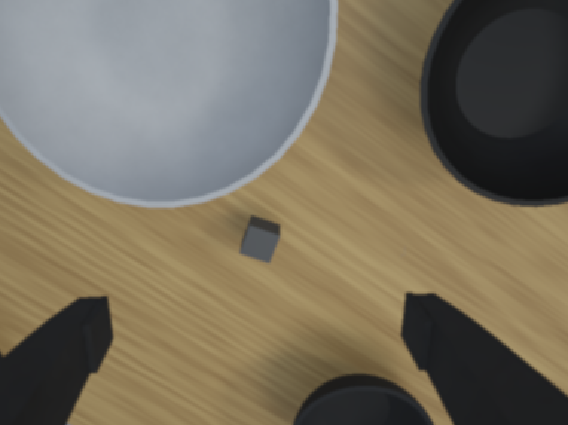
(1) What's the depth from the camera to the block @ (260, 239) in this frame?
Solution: Approx. 24.3 cm.
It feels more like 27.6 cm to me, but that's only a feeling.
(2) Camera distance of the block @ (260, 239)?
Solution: Approx. 24.3 cm.
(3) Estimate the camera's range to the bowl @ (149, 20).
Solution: Approx. 21.9 cm.
